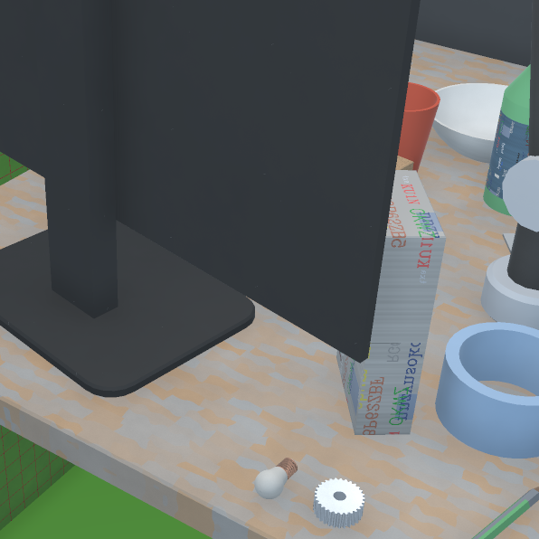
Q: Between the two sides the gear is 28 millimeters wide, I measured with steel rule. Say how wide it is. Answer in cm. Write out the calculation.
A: Real size ≈ 2.8 cm (as stated)
So the width is 2.8 cm.
